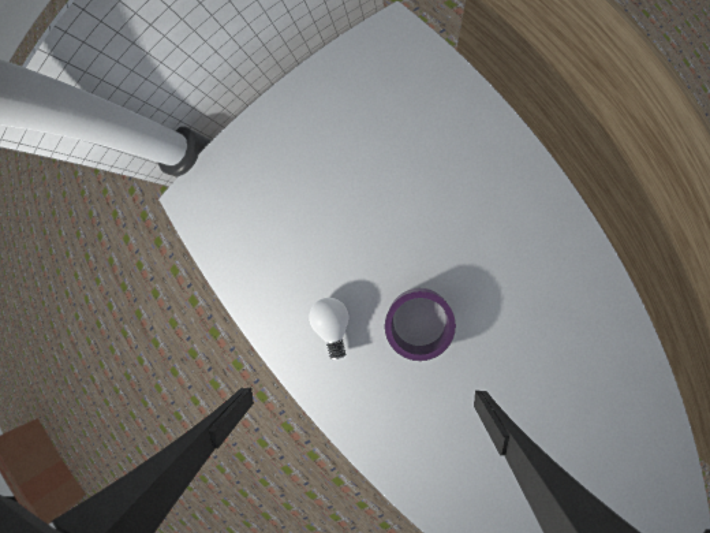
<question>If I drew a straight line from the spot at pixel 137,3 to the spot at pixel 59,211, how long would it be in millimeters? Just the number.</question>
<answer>2055</answer>
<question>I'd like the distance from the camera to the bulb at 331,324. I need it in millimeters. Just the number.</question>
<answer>442</answer>
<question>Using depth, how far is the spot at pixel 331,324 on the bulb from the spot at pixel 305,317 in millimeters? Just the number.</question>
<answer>76</answer>
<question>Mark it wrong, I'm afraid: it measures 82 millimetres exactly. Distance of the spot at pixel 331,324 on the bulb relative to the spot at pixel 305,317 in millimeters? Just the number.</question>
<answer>82</answer>
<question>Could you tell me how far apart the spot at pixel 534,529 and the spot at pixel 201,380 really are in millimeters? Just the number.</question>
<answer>1513</answer>
